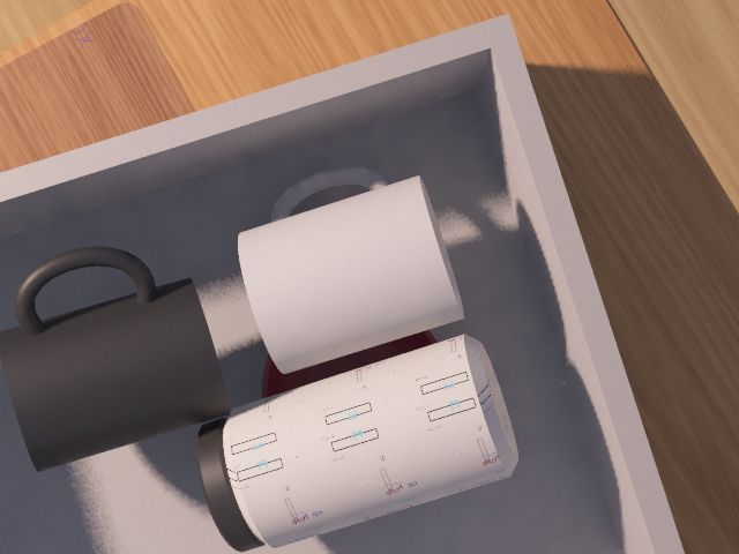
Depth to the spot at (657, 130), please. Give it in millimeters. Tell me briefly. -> The depth is 872 millimetres.
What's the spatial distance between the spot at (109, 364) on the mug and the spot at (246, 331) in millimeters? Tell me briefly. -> About 127 millimetres apart.
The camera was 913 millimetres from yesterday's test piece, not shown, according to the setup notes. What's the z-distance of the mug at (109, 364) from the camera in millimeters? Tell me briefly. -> It's about 750 millimetres away.
